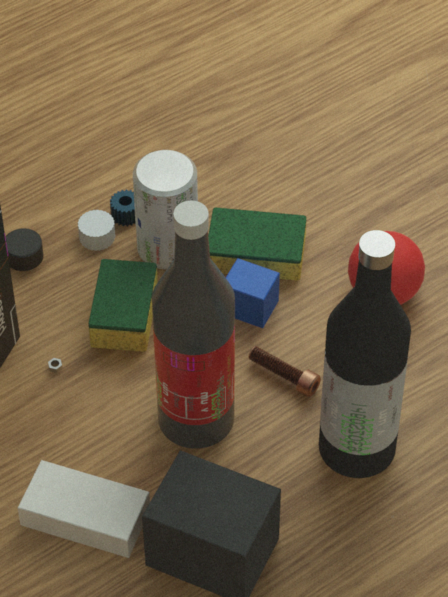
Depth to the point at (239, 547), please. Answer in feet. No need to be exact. 5 ft
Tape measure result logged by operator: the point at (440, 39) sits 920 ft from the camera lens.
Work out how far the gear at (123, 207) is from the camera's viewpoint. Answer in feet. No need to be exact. 6 ft
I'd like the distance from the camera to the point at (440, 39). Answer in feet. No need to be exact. I think there's been a mix-up: it looks like 7 ft, not 920 ft.
